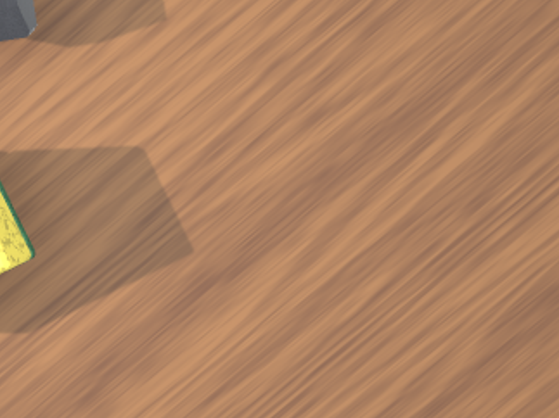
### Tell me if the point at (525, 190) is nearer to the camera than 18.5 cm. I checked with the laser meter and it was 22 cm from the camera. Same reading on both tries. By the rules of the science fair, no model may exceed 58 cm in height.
No.

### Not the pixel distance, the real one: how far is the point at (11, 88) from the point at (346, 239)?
Approximately 15 cm.

